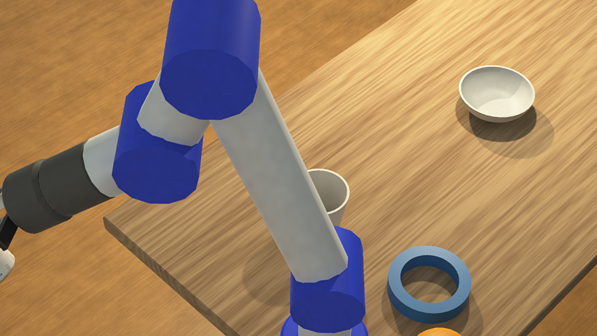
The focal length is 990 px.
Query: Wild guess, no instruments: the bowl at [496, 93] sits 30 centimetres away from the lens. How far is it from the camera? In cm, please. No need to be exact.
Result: About 154 centimetres
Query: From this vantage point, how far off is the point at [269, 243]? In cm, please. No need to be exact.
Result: About 134 centimetres
